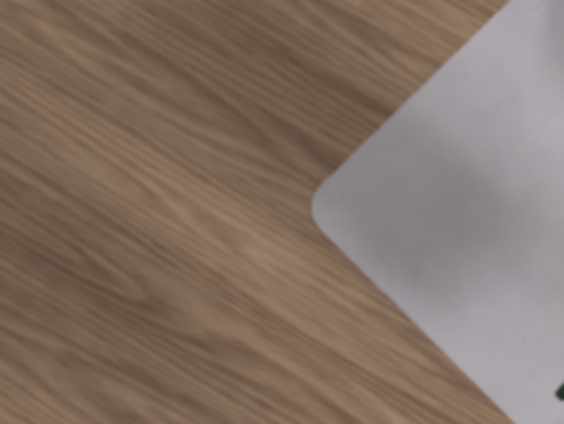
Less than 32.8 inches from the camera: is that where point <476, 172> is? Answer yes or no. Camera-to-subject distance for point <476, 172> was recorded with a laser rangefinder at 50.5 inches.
no
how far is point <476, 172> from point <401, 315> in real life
approx. 3.8 inches
